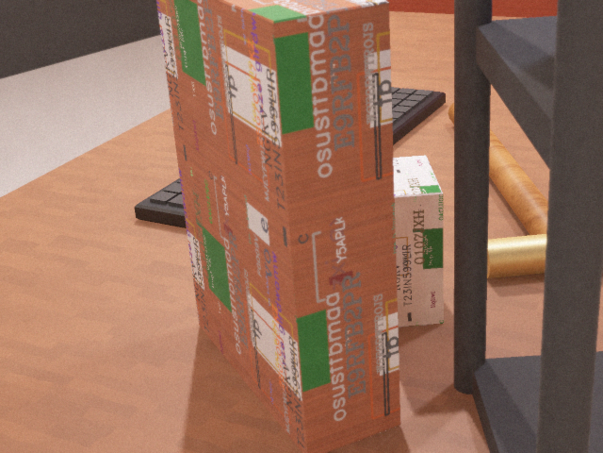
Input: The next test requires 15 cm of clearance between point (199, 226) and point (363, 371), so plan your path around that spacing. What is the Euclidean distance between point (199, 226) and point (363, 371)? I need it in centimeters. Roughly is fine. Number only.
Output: 14
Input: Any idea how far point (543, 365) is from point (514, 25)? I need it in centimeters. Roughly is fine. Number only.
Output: 18
